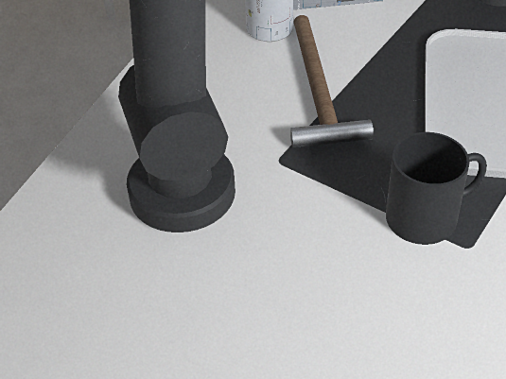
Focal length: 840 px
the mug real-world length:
5.3 in
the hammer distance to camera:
46.1 in
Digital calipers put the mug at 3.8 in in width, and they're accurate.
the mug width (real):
3.8 in
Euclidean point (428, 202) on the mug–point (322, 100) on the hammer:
10.6 in
